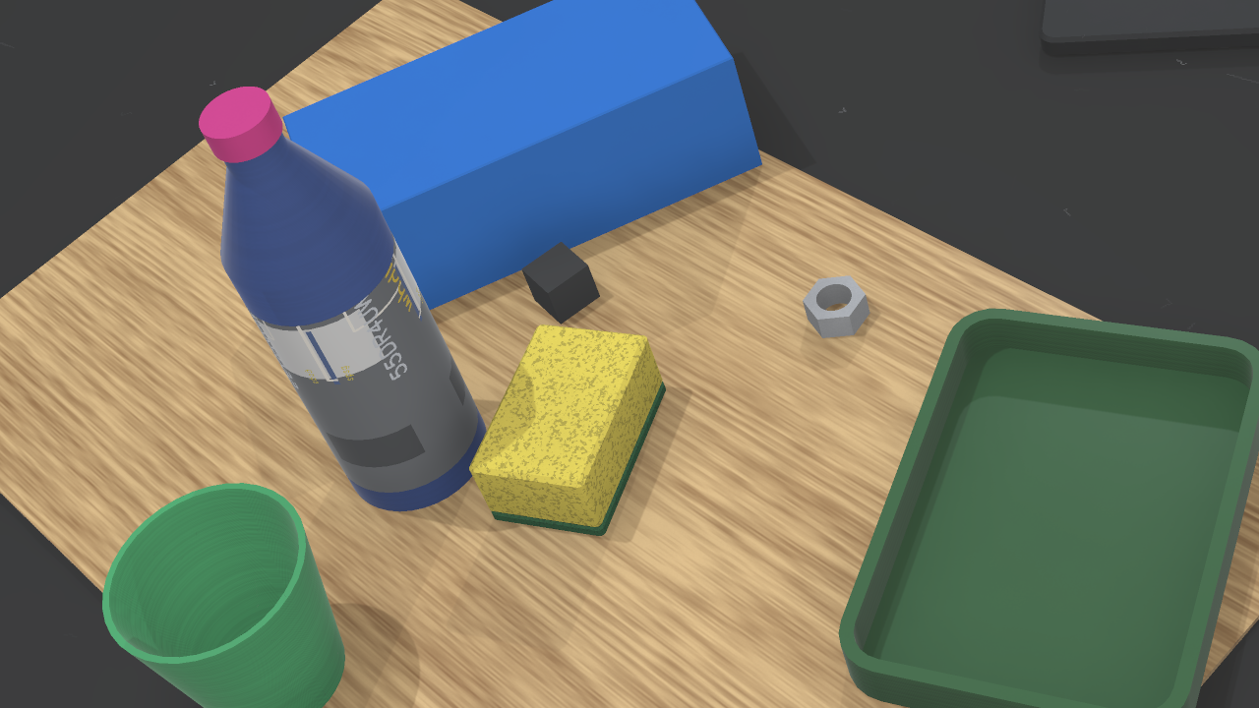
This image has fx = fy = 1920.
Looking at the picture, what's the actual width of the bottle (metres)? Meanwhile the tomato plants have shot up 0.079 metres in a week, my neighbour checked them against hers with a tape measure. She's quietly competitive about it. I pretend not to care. 0.067 metres.
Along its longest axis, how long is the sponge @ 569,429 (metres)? 0.095 metres.
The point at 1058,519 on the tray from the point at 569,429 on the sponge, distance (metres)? 0.214 metres.
